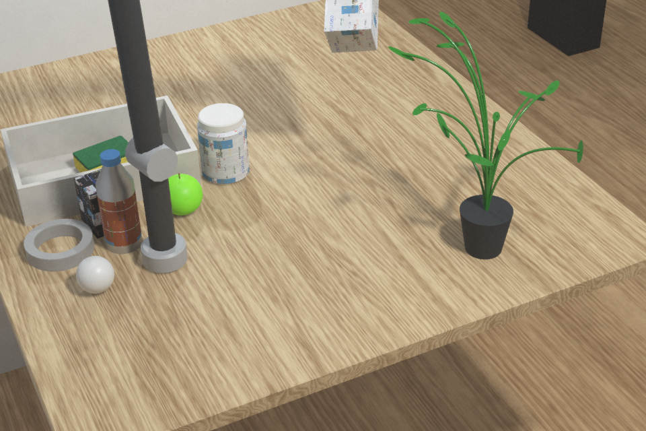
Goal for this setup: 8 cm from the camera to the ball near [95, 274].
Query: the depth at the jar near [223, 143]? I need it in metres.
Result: Around 1.83 m.
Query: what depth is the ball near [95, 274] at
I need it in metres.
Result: Around 1.62 m.
